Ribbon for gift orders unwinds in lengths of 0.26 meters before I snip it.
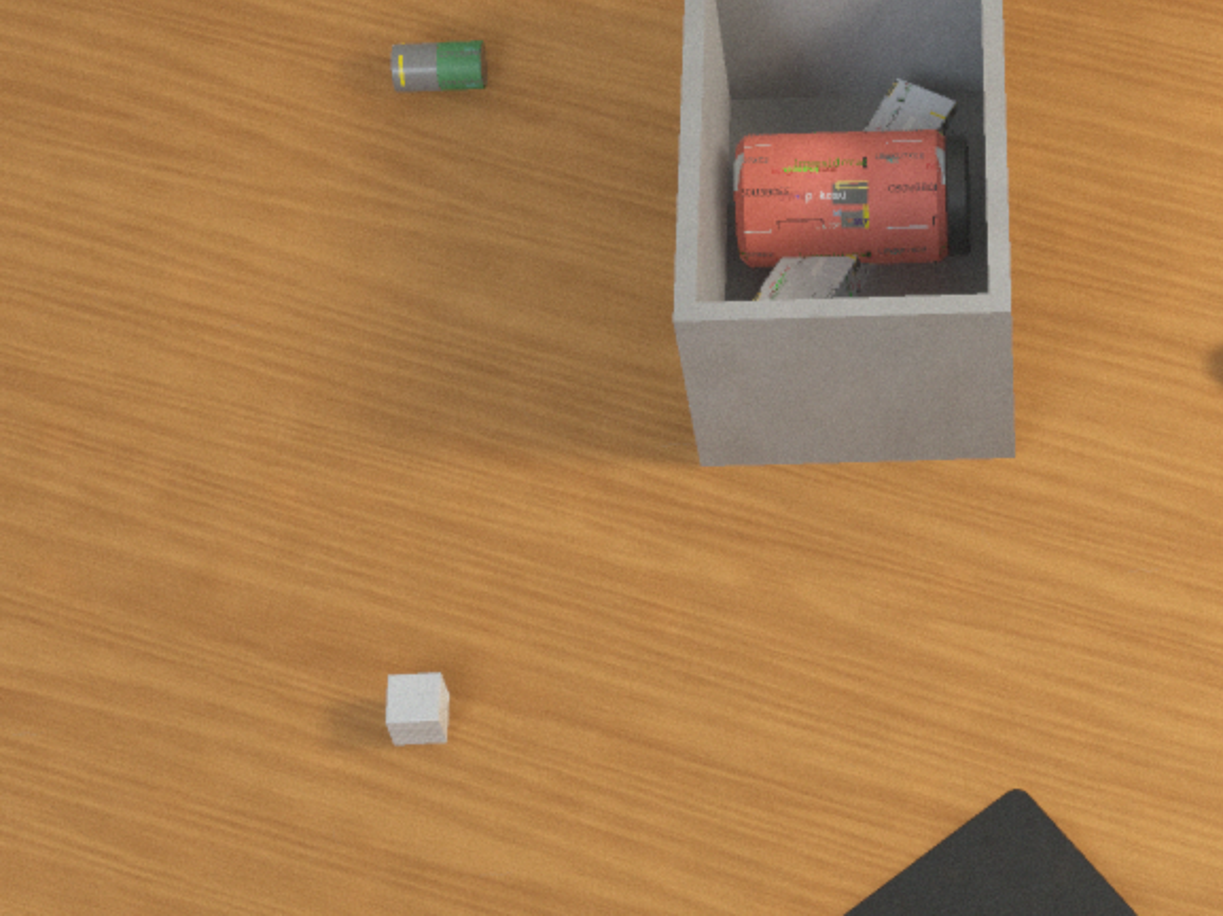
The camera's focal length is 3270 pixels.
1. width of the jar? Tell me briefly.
Just about 0.08 meters.
